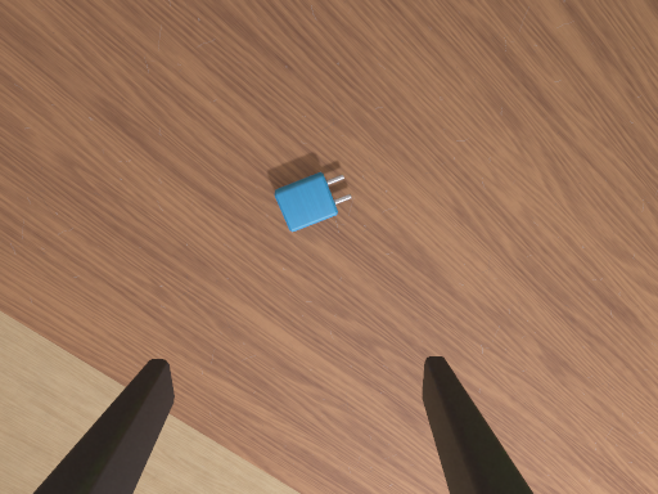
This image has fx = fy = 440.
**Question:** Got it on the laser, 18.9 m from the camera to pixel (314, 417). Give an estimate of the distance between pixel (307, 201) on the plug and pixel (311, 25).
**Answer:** 5.6 inches

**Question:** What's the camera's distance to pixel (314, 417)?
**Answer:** About 18.9 inches, going by the photo. Is 18.9 m a typo?

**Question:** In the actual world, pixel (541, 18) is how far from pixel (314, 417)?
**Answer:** 17.3 inches

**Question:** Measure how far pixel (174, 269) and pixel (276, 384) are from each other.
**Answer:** 6.4 inches

